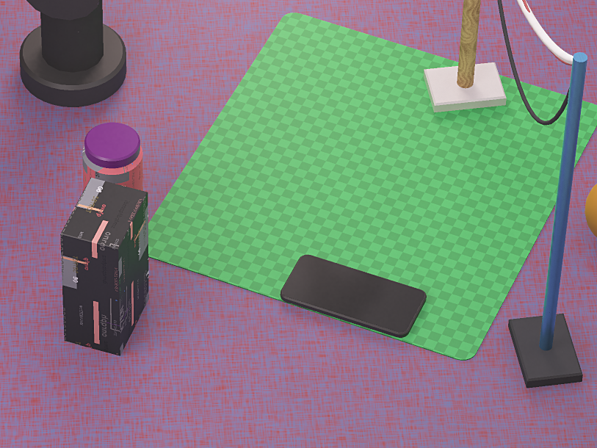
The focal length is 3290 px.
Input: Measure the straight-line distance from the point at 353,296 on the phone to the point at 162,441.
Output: 0.29 m
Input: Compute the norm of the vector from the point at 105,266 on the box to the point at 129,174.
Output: 0.15 m
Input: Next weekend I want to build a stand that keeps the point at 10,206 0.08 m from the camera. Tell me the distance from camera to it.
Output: 3.7 m
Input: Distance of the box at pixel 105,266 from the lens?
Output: 3.46 m
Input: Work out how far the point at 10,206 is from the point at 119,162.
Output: 0.2 m
